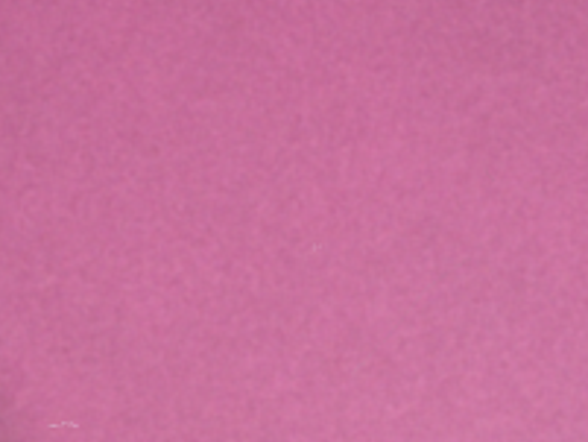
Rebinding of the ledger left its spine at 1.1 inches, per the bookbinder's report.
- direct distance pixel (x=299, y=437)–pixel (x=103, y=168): 2.3 inches
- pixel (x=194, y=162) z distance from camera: 8.2 inches
